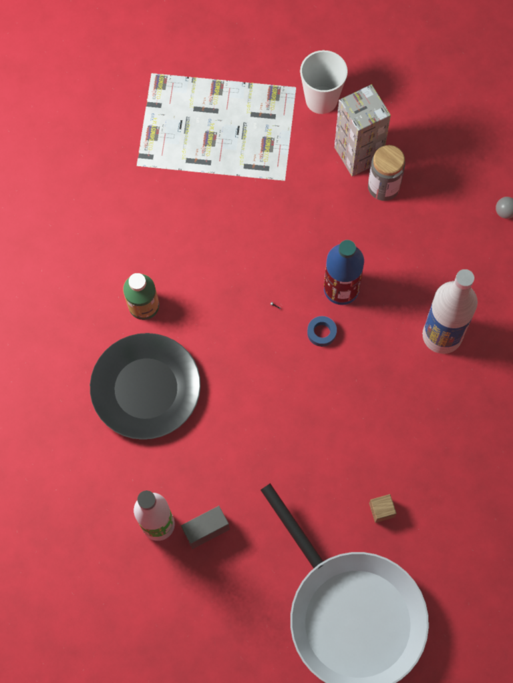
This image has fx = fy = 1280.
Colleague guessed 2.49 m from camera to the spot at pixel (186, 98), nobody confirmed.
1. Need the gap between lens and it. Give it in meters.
about 2.6 m
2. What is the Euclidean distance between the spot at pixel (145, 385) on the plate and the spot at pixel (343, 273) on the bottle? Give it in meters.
about 0.43 m
